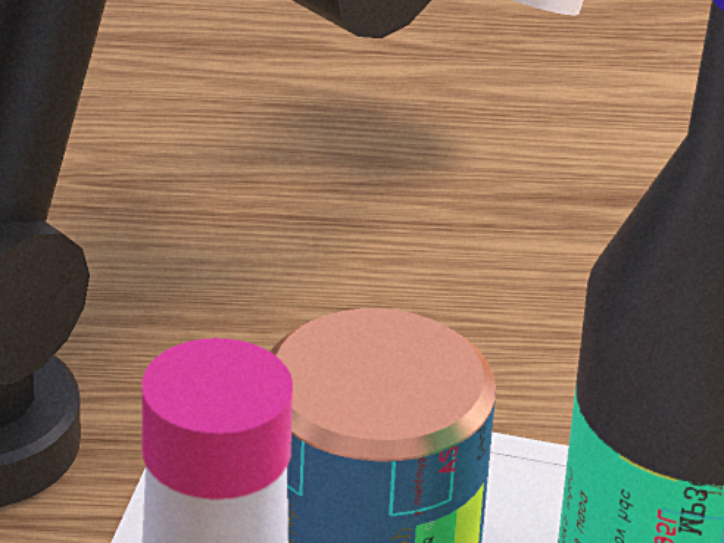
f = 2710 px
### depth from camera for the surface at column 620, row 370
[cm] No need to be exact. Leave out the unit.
75

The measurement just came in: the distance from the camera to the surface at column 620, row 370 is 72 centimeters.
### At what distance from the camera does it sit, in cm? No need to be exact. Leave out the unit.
72

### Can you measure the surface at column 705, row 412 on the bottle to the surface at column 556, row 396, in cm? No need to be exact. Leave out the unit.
71

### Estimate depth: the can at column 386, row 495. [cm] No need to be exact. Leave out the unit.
80

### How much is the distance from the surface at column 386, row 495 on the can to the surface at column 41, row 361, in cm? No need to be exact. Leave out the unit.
53

